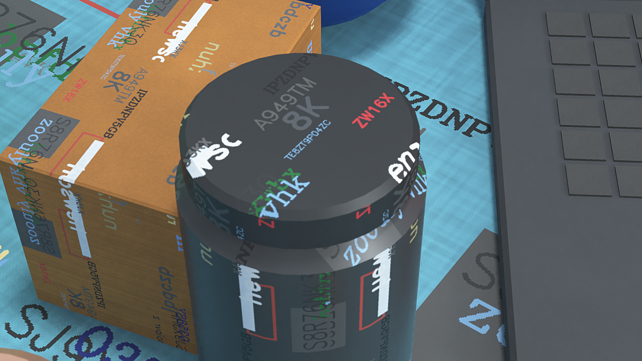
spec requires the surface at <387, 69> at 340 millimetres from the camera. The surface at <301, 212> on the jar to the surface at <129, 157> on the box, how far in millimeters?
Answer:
93 millimetres.
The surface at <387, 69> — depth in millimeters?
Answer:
505 millimetres.
